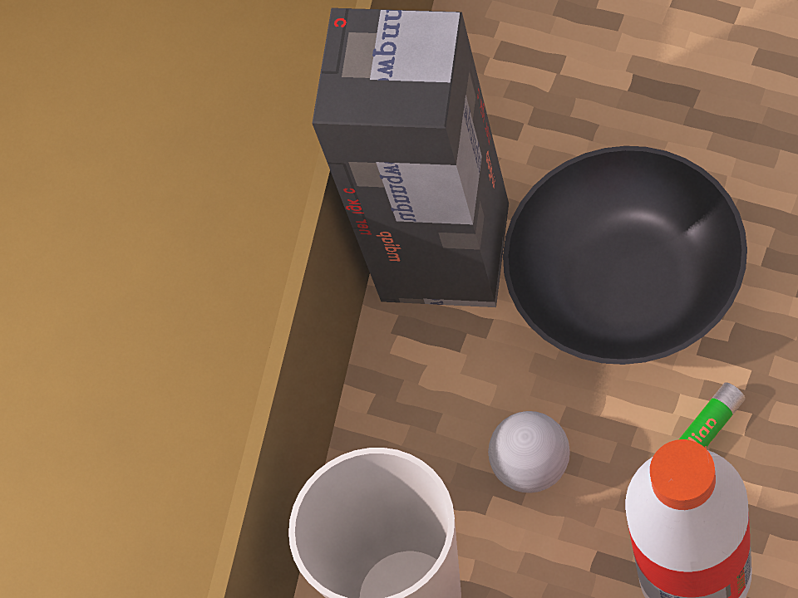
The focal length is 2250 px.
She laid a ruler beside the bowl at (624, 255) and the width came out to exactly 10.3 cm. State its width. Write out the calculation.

True size = 10.3 cm (as stated)
No estimate is needed, so the answer is 10.3 cm.
